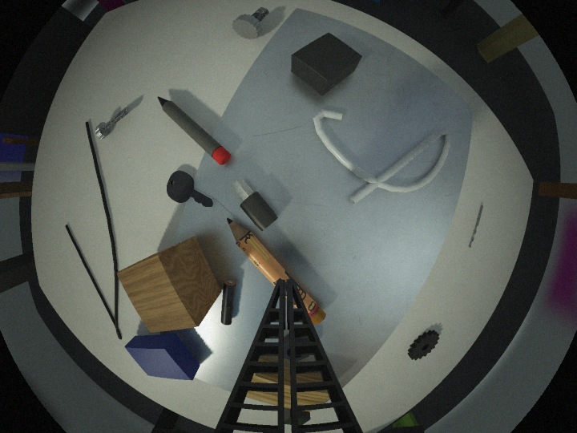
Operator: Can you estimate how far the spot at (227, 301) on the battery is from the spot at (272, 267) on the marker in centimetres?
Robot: 5.3 cm
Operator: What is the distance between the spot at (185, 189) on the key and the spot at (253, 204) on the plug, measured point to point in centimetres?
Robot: 6.3 cm
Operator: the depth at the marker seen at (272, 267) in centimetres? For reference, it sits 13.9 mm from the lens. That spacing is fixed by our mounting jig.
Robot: About 13.9 cm, going by the photo. Is 13.9 mm a typo?
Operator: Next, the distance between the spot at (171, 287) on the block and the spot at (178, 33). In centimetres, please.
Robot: 26.7 cm
